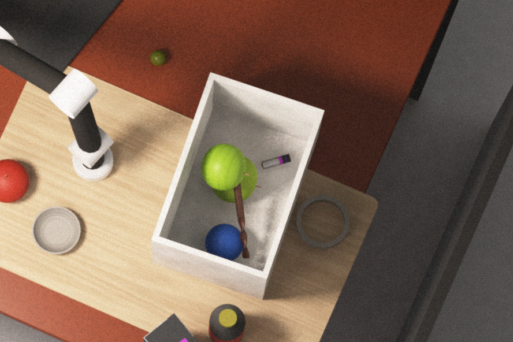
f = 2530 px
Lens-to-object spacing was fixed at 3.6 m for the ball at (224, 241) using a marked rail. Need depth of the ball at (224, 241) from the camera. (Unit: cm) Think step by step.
Depth = 360.0 cm (from the question)
Answer: 360.0 cm
